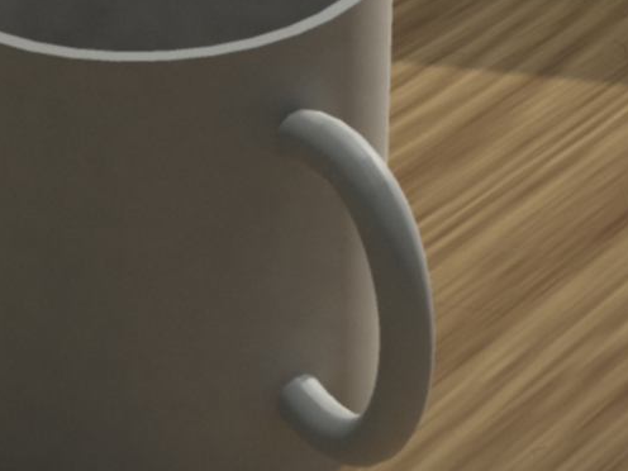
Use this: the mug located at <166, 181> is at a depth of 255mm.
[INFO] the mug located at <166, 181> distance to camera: 255mm
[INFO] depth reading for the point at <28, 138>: 255mm
